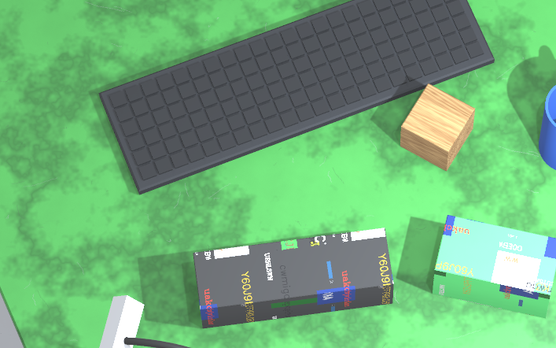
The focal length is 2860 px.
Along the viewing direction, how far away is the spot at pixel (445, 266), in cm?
Maybe 310 cm.

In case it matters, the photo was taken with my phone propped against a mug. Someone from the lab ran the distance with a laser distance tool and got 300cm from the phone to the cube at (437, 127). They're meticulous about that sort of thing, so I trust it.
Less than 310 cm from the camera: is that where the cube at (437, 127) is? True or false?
True.

